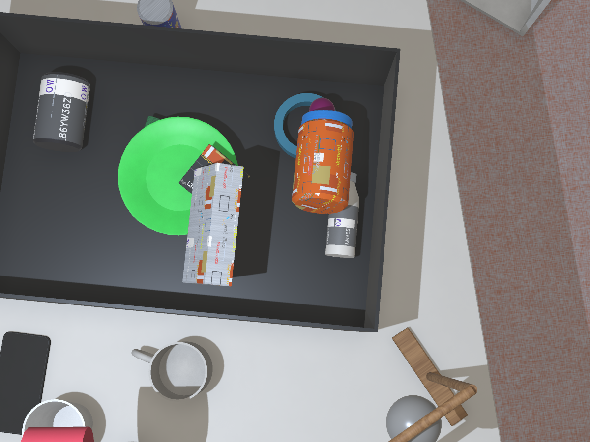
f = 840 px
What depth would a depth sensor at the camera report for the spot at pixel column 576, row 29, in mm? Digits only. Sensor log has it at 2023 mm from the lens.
2023

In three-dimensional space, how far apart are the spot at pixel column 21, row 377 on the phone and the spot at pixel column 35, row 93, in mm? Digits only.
424

